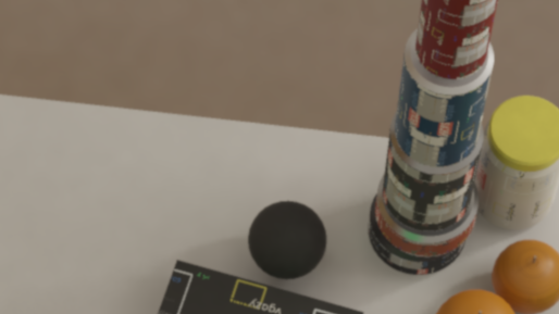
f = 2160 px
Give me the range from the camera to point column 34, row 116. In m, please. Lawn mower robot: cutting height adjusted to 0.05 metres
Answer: 1.91 metres.
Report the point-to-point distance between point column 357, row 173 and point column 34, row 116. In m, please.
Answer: 0.29 metres.
